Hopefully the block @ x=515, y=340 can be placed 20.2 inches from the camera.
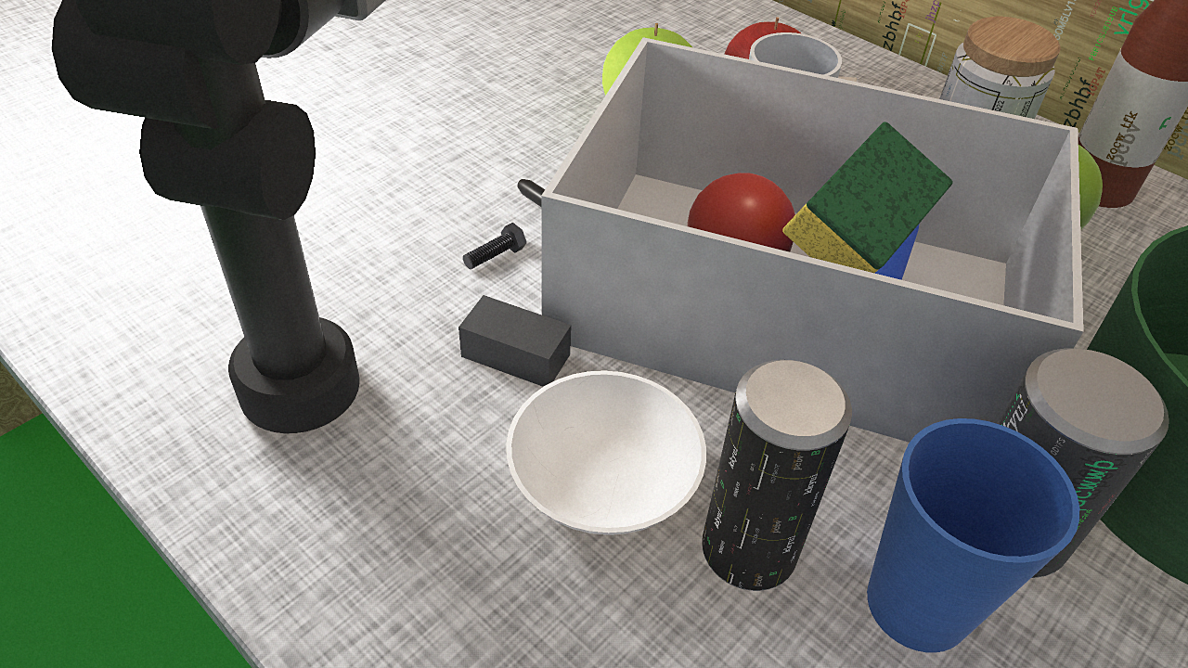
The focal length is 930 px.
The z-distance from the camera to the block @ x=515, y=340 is 23 inches.
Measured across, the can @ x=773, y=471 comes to 2 inches.
